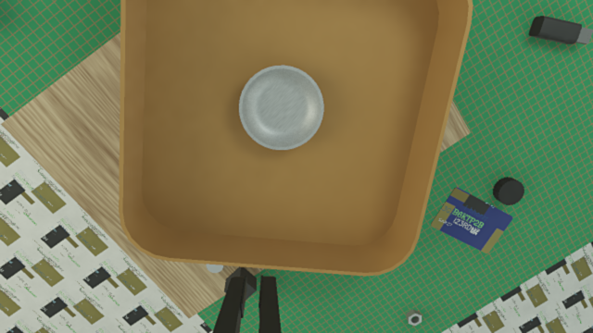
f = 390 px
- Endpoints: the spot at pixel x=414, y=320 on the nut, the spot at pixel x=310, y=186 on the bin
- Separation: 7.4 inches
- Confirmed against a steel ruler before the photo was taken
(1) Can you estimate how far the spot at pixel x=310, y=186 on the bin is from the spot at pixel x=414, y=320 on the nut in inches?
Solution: 7.4 inches
